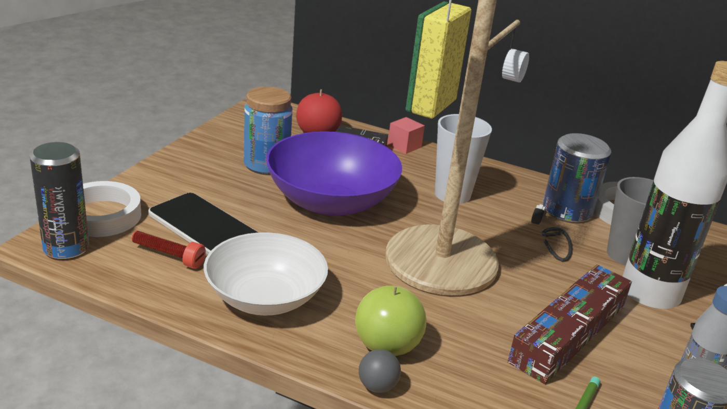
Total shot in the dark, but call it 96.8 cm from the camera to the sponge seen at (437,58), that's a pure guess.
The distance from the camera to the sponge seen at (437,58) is 74.7 cm.
